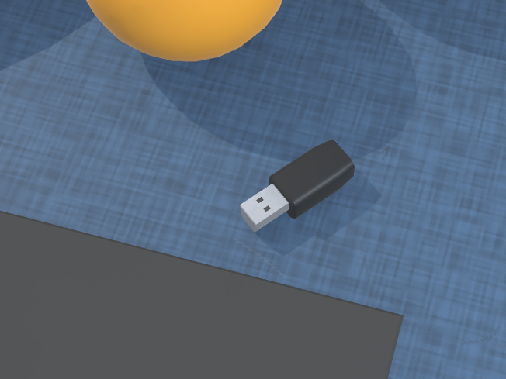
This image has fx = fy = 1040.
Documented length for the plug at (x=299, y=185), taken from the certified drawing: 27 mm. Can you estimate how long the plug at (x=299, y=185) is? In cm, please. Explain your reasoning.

Physical size = 2.7 cm (as stated)
No estimate is needed, so the answer is 2.7 cm.
